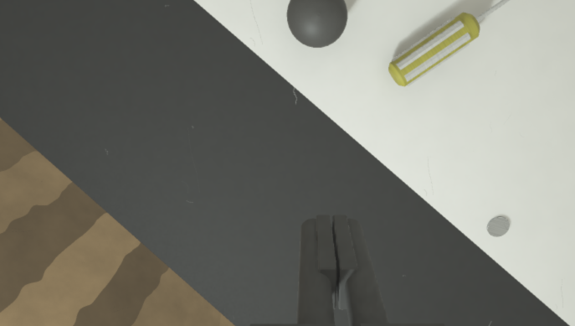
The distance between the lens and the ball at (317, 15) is 22.1 centimetres.
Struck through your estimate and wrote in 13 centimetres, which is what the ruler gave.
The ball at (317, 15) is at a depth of 13 centimetres.
